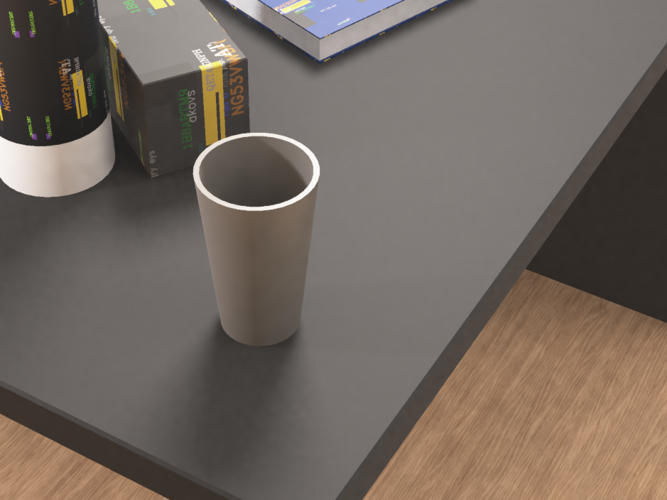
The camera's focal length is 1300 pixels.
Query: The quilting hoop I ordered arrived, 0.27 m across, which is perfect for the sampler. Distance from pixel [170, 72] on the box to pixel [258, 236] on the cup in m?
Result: 0.182
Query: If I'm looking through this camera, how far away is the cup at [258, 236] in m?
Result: 0.662
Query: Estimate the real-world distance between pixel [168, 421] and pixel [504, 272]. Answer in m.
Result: 0.225
